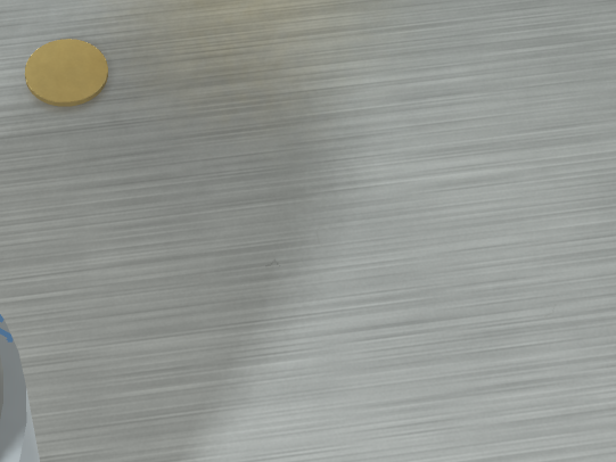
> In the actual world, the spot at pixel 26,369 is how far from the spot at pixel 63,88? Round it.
9 centimeters
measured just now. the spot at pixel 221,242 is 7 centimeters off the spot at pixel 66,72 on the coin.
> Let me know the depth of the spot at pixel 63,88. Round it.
48 centimeters
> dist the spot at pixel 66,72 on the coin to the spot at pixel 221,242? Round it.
7 centimeters
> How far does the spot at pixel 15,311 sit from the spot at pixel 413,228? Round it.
11 centimeters
